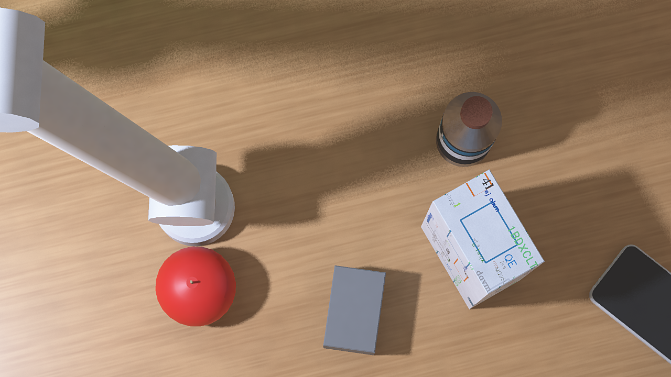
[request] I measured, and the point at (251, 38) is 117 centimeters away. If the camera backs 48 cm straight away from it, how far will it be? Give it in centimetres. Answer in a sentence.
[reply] That would be 165 cm.
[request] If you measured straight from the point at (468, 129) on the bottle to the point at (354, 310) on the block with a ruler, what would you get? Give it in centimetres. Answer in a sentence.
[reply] It comes to 17 cm.
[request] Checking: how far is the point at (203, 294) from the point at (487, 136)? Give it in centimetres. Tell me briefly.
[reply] Straight line: 26 cm.
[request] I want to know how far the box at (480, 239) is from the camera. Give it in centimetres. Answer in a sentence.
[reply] The camera is 101 cm from the box at (480, 239).
